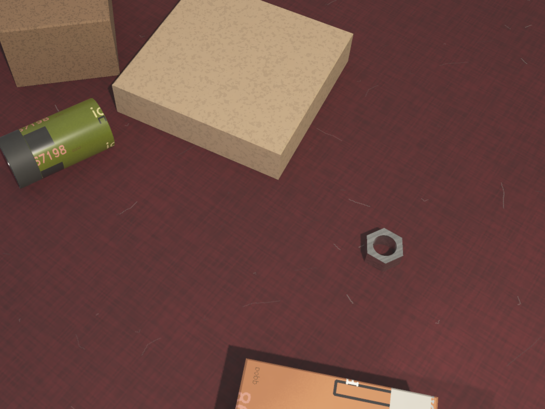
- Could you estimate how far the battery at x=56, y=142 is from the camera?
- 33.4 centimetres
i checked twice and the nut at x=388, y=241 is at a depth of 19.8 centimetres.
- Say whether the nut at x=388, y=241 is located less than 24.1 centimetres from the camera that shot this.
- Yes
